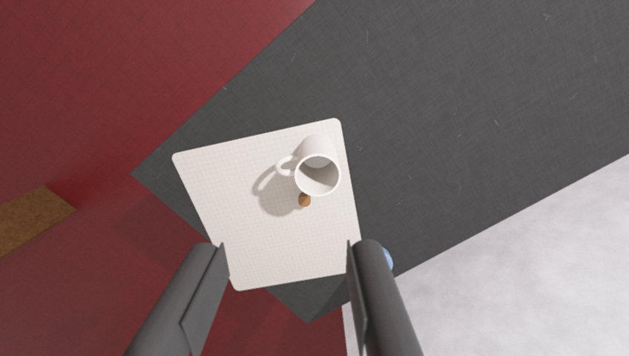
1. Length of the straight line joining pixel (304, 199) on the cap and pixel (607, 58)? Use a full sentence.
Taking depth into account, pixel (304, 199) on the cap and pixel (607, 58) are 21.6 inches apart.
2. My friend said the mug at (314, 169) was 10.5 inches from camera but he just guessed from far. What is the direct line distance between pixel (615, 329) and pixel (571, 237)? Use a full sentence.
The direct distance between pixel (615, 329) and pixel (571, 237) works out to 8.5 inches.
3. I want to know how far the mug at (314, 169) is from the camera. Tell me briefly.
The depth at the mug at (314, 169) is 18.6 inches.
